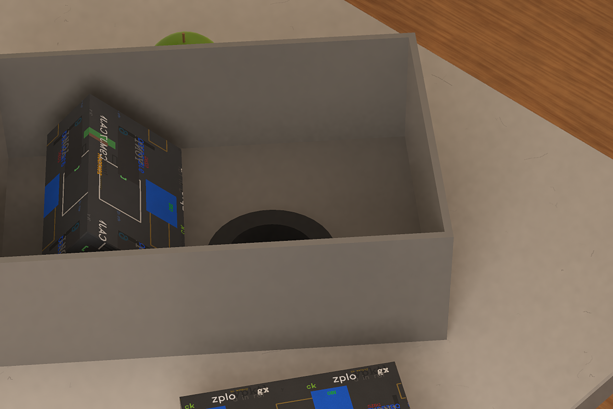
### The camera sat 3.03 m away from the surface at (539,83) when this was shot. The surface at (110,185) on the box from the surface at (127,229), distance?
0.04 m

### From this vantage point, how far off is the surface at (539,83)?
3.03 m

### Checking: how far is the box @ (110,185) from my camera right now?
1.5 m

